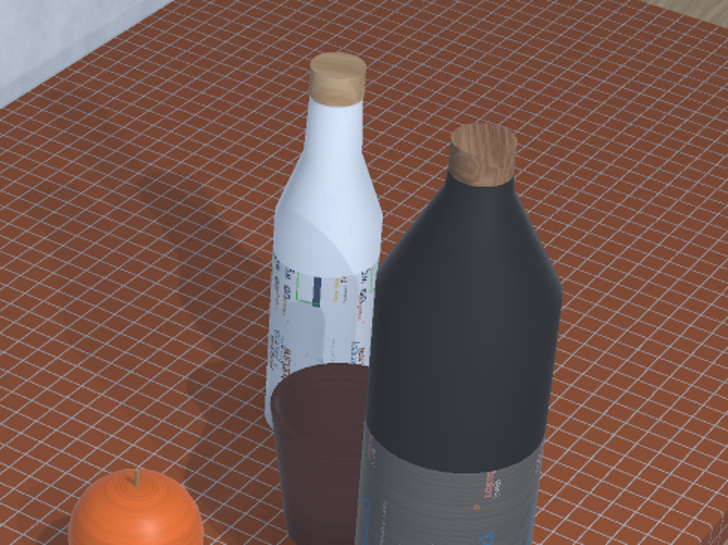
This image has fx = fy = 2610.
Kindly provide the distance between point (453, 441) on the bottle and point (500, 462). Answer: About 28 millimetres.
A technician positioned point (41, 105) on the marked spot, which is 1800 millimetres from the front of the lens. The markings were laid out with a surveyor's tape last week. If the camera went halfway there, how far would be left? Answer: It works out to 900 millimetres.
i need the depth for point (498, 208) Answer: That's 1177 millimetres.
